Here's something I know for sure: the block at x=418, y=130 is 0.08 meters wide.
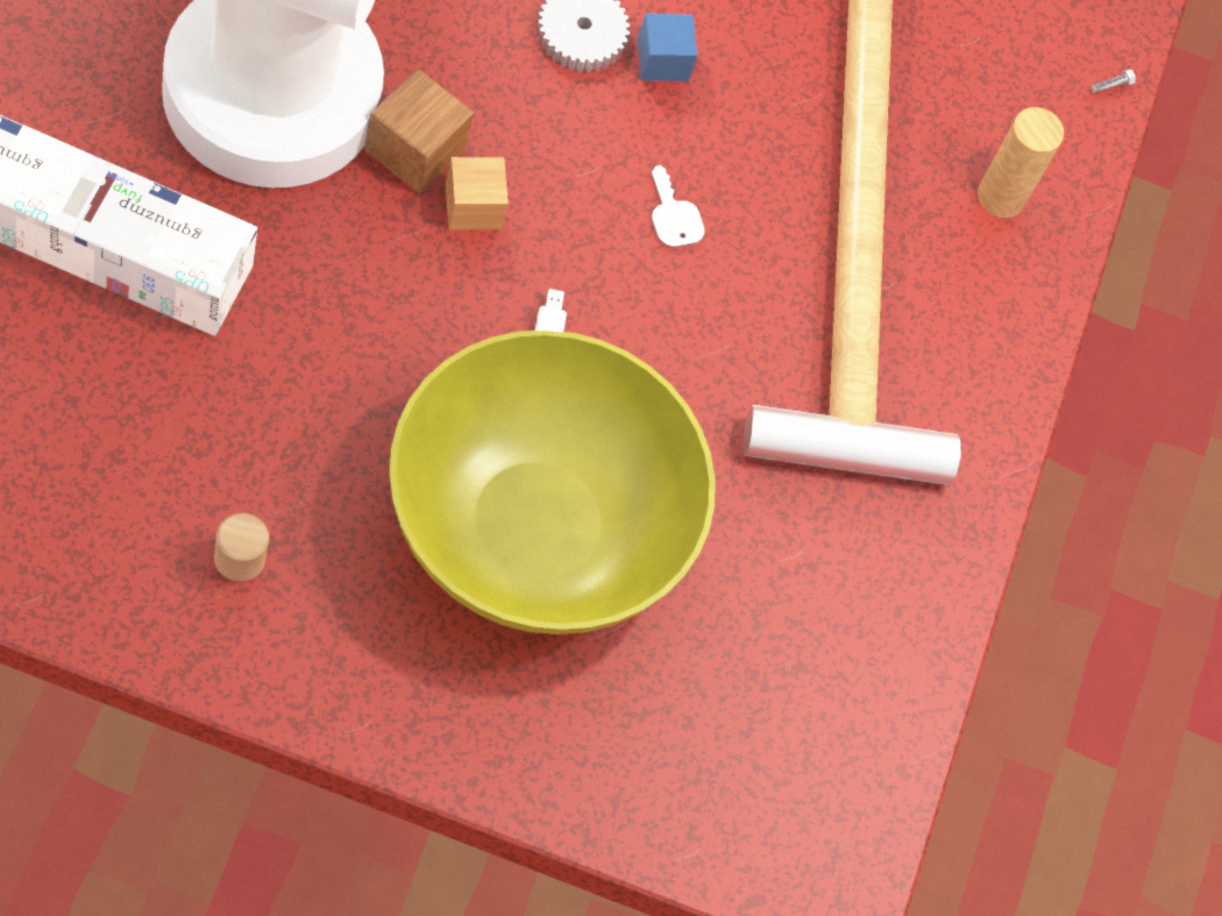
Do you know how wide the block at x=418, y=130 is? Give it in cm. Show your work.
Actual size = 8.0 cm (given)
Answer: 8.0 cm
